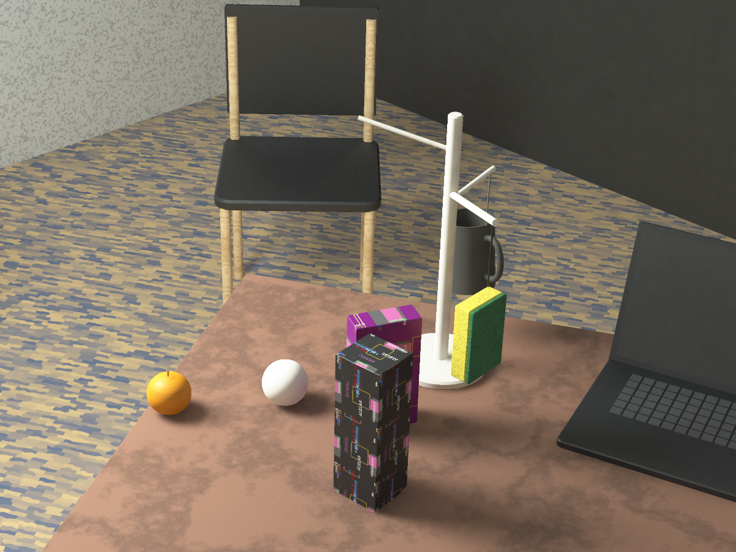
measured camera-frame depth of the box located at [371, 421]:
168 cm.
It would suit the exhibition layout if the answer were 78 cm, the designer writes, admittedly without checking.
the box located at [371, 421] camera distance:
168 cm.
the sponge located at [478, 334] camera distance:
179 cm.
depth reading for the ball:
191 cm.
